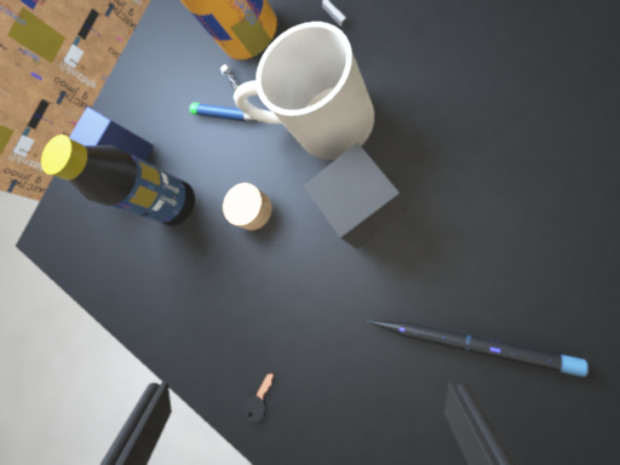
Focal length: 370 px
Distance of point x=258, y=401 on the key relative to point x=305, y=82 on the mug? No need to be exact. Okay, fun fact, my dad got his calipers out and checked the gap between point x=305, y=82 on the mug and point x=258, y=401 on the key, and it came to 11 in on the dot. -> 11 in
